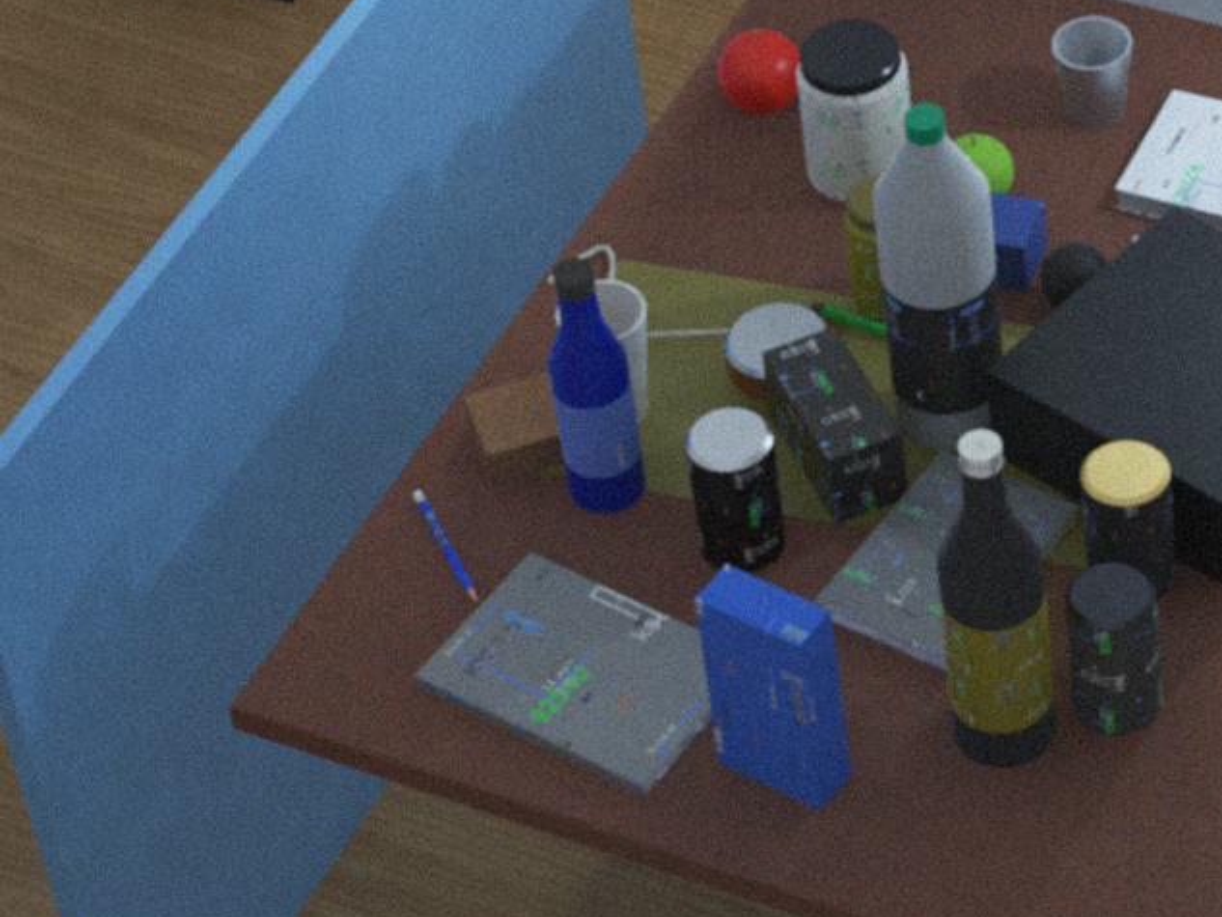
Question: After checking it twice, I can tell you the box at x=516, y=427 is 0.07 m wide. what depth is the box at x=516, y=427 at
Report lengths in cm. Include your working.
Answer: Physical size = 7.0 cm (given)
Edges: (475, 441), (554, 418)
Apparent size = √((554 - 475)² + (441 - 418)²) = 82 px
Focal length ≈ 5060 px
Depth = focal length × physical size / apparent size = 5060 × 7.0 / 82 = 432.0 cm
